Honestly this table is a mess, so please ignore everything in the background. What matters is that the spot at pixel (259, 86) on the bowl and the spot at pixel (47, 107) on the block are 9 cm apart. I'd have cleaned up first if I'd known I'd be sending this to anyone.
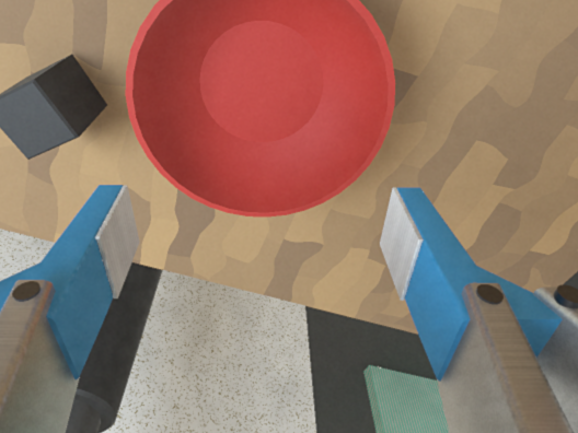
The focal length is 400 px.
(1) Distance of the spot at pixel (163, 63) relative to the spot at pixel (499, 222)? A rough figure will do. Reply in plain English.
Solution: Straight line: 21 cm.
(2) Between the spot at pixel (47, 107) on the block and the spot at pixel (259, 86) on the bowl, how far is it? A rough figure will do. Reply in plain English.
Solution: The answer is 9 cm.
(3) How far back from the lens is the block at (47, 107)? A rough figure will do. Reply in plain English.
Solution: That's 15 cm.
